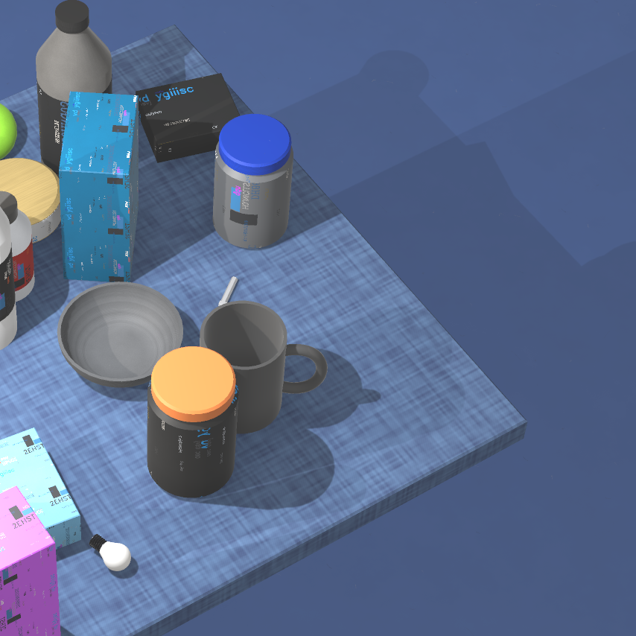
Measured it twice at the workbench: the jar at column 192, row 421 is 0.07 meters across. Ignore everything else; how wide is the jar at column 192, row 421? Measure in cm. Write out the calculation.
Actual span = 7.0 cm (given)
There's nothing to calculate: the width is 7.0 cm.
